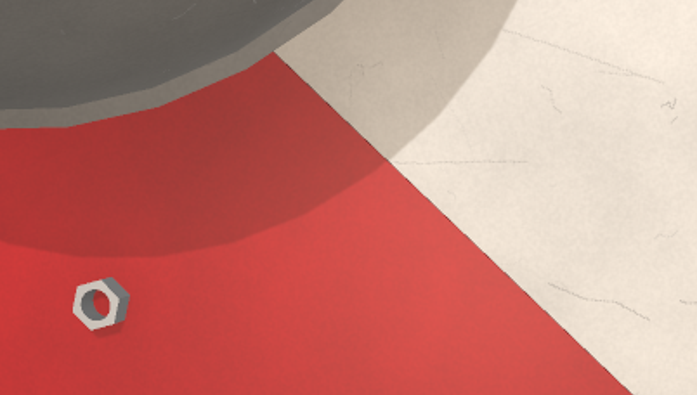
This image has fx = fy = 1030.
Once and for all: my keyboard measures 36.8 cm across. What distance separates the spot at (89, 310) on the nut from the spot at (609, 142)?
11.4 cm
